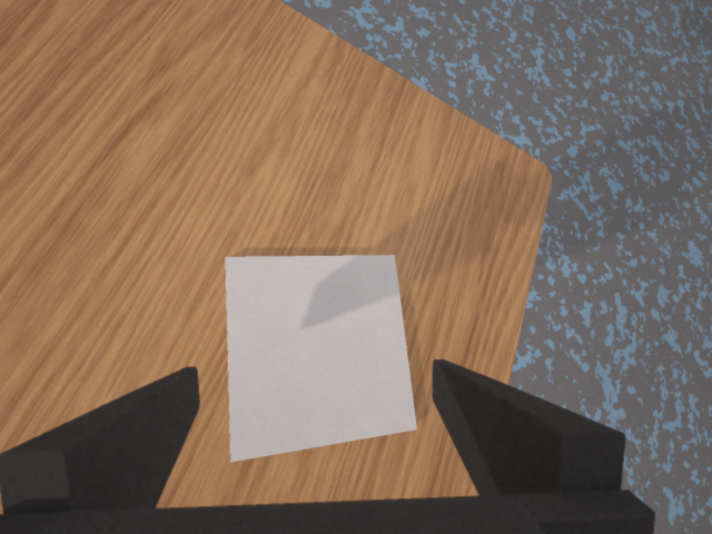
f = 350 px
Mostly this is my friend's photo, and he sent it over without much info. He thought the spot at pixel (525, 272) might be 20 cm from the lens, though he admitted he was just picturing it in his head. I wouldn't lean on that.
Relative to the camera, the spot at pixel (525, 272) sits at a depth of 24 cm.
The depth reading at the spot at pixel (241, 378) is 16 cm.
